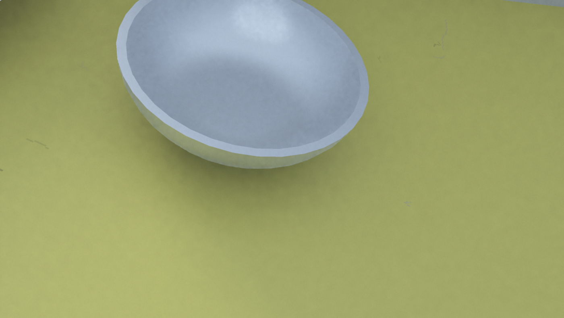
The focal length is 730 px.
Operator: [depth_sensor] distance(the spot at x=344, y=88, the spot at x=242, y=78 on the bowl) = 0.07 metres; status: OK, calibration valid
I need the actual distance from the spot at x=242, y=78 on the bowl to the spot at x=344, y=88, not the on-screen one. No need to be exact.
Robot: 0.07 metres.
